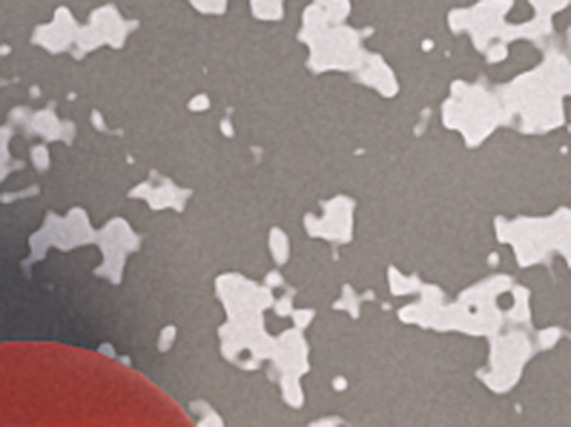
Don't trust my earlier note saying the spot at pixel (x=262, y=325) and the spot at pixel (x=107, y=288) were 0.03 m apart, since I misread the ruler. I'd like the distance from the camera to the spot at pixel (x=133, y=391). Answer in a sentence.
Relative to the camera, the spot at pixel (x=133, y=391) sits at a depth of 0.199 m.
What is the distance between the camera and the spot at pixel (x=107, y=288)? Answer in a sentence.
The camera is separated from the spot at pixel (x=107, y=288) by 0.237 m.
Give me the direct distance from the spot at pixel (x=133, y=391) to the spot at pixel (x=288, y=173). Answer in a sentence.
The direct distance between the spot at pixel (x=133, y=391) and the spot at pixel (x=288, y=173) works out to 0.058 m.
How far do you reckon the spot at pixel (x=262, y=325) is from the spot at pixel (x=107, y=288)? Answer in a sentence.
The 3D distance between the spot at pixel (x=262, y=325) and the spot at pixel (x=107, y=288) comes to 0.029 m.
